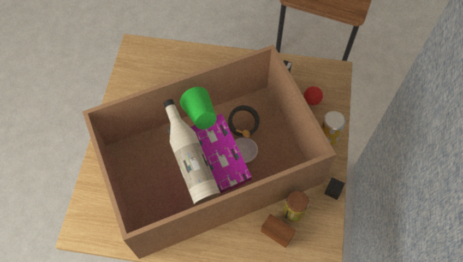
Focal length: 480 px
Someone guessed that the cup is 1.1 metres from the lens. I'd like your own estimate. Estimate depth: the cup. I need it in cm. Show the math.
Physical span ≈ 12.6 cm
Endpoints: (190, 88), (205, 129)
Span in pixels = sqrt((205 - 190)^2 + (129 - 88)^2) = 44 px
Depth = focal length * physical span / span in pixels = 480 * 12.6 / 44 = 137.5 cm
